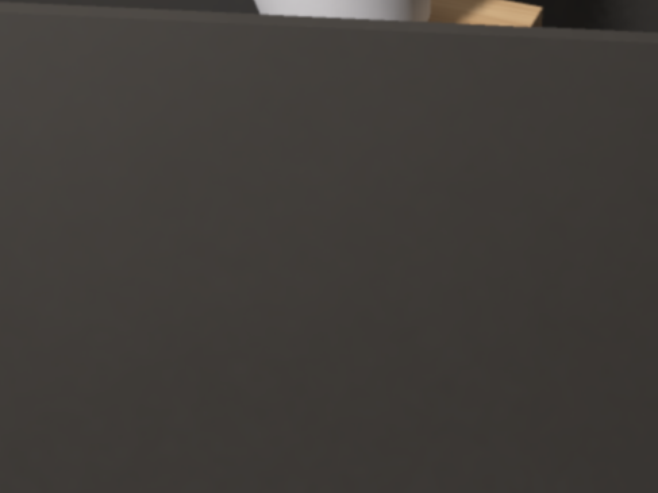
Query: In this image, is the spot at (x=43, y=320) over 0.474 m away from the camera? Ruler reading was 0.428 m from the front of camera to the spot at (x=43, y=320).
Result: No.
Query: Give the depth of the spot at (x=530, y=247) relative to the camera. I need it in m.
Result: About 0.425 m.
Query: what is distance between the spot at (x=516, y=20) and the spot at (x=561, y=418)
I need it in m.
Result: About 0.143 m.
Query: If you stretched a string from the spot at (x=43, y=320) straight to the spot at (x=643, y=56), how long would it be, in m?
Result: About 0.145 m.
